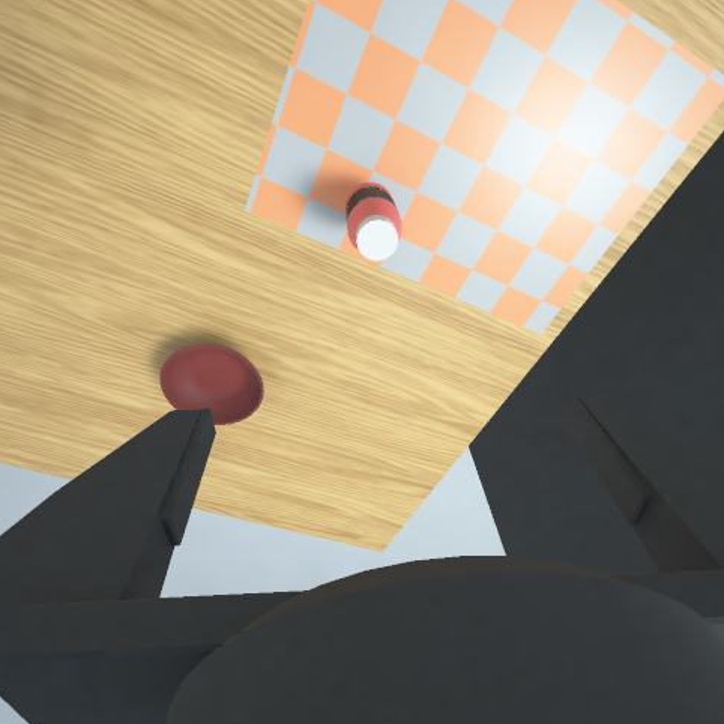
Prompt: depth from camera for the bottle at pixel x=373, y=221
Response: Maybe 317 mm.

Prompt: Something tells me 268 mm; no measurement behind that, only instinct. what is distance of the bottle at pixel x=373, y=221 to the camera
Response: It's 317 mm away.

